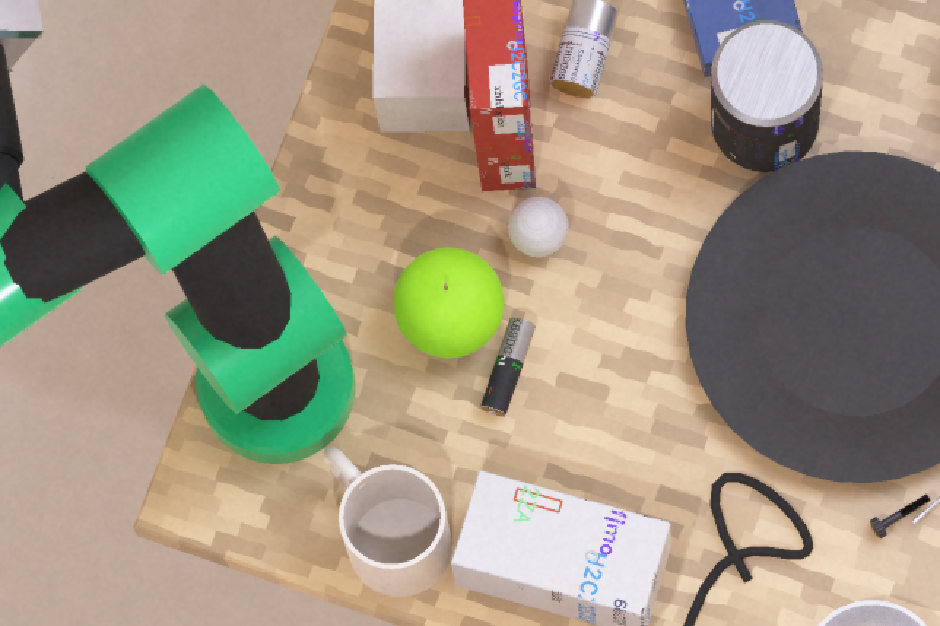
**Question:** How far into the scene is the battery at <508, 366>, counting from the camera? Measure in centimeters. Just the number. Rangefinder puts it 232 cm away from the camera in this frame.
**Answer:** 232

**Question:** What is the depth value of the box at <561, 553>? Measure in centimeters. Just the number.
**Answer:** 226

